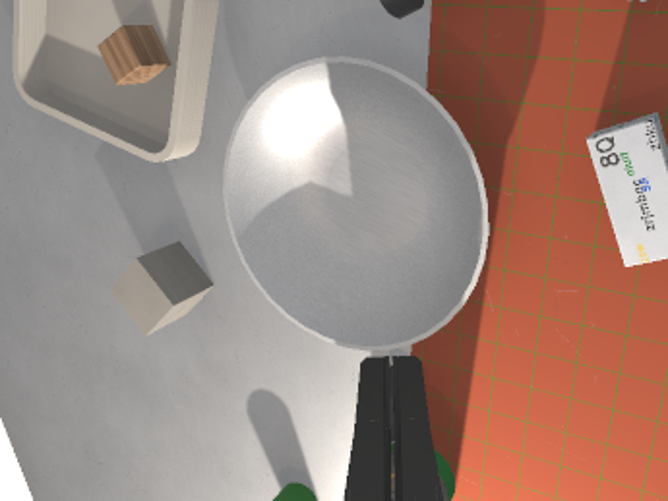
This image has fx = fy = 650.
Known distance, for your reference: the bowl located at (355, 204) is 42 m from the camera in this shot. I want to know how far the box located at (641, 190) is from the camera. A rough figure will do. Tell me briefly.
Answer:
Maybe 30 centimetres.
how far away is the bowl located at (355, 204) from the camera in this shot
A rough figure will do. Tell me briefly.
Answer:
42 m can't be right. It looks like about 42 centimetres.
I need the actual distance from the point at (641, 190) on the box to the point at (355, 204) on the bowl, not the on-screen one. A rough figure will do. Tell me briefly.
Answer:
My estimate is 18 centimetres.
